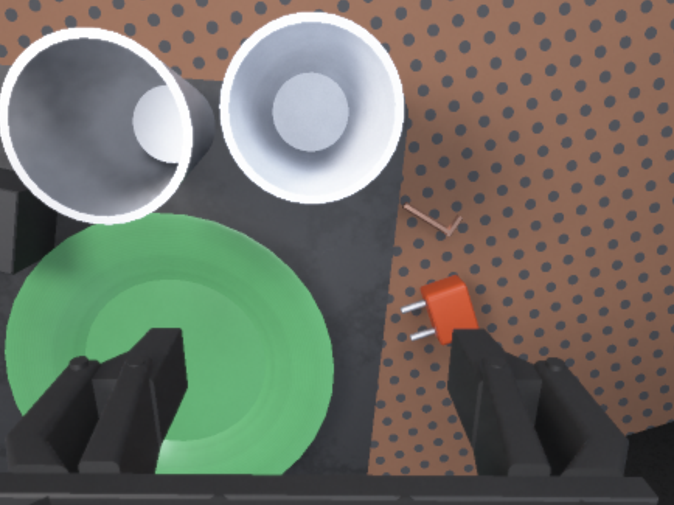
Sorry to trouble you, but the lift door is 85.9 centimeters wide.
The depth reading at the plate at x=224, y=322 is 29.9 centimeters.
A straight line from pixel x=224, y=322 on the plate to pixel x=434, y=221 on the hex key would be 13.9 centimeters long.
